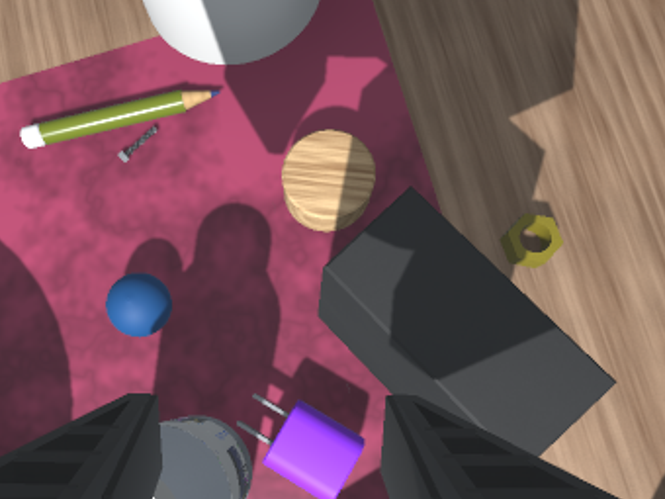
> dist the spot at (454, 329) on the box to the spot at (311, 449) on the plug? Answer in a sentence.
It's about 89 mm.
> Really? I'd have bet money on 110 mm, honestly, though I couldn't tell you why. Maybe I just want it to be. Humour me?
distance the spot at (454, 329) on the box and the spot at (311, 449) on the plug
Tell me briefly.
Somewhere around 89 mm.
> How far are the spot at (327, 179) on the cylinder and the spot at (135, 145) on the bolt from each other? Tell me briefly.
Close to 92 mm.
